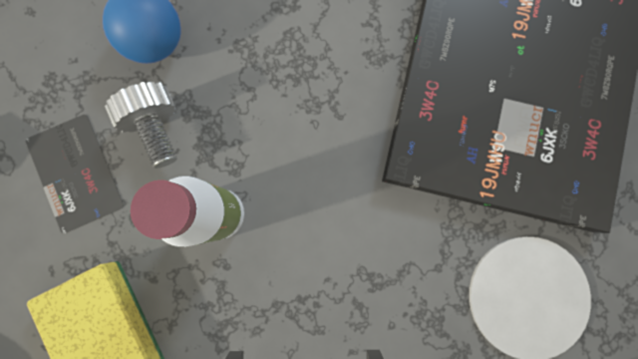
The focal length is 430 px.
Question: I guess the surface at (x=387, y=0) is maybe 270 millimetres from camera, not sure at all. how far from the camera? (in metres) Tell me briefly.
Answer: Estimated at 0.37 meters.

